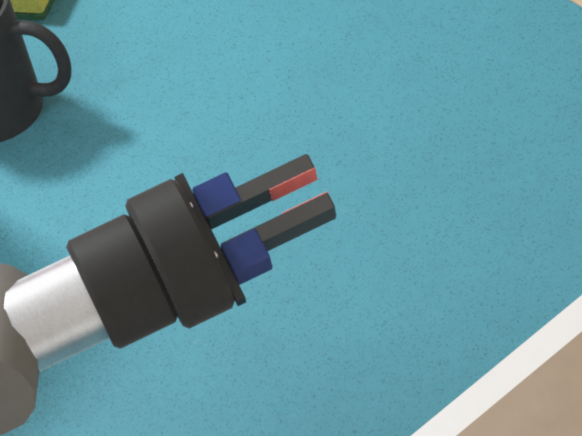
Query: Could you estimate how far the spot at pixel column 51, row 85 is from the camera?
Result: 207 cm
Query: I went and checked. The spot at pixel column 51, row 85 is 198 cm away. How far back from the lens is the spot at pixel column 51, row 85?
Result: 198 cm
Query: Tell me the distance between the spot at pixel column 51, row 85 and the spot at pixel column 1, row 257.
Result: 14 cm
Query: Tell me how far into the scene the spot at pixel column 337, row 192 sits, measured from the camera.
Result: 190 cm
